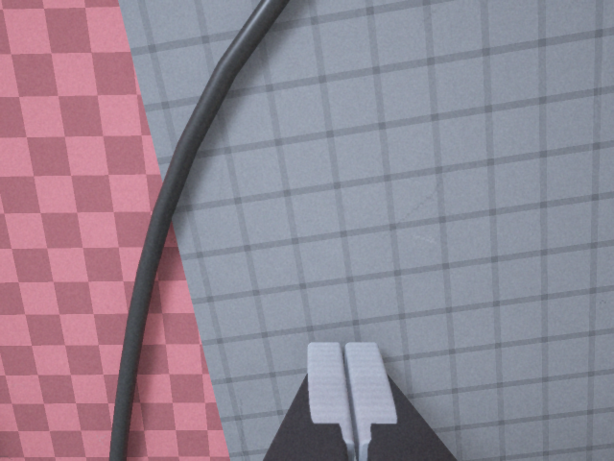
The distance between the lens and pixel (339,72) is 10.8 cm.
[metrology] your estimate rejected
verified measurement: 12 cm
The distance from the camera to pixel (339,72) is 12 cm.
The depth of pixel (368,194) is 12.9 cm.
